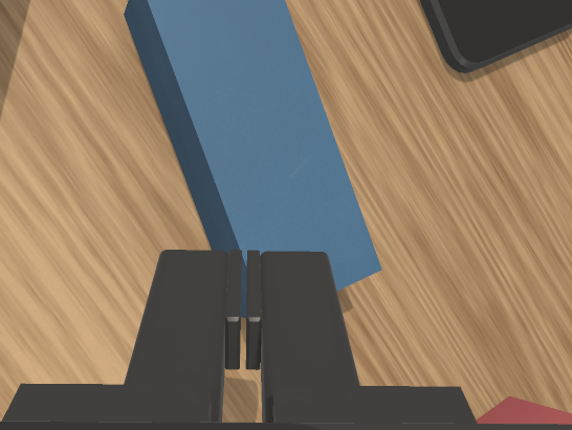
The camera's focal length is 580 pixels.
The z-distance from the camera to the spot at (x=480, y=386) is 221 mm.
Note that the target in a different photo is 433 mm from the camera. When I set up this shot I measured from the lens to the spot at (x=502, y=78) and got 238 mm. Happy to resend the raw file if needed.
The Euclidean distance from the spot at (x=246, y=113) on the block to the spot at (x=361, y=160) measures 60 mm.
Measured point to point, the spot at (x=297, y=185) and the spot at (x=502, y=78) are 119 mm apart.
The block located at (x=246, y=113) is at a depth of 163 mm.
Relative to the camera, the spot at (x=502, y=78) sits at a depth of 238 mm.
